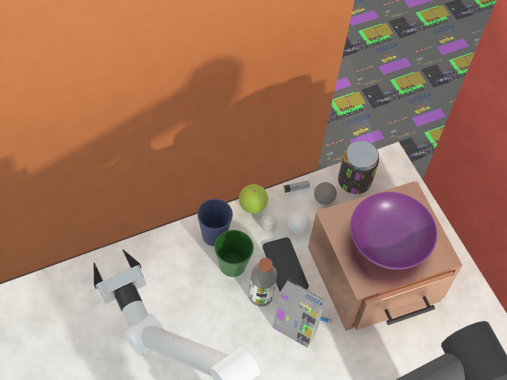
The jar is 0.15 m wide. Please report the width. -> 0.15 m
